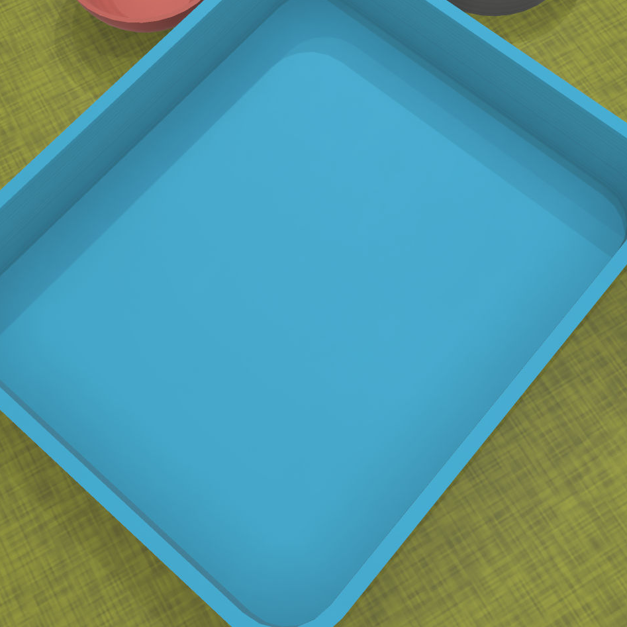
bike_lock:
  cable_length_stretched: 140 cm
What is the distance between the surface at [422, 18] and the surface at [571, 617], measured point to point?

about 32.5 cm

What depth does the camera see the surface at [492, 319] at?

about 46.9 cm

